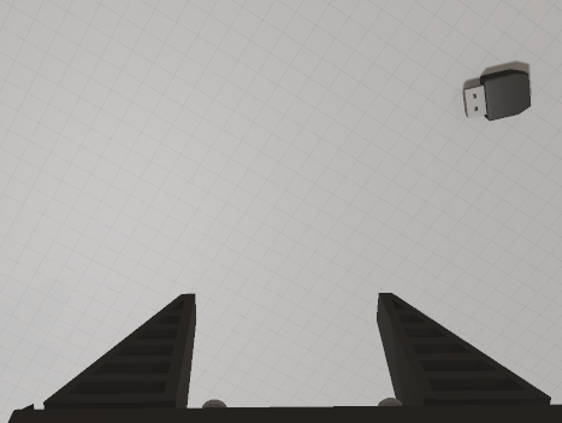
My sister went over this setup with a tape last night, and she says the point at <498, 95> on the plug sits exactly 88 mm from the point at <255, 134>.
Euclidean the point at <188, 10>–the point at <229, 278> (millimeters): 107
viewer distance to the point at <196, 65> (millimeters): 236
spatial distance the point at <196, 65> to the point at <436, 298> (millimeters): 137
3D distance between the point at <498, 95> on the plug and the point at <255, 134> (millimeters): 88
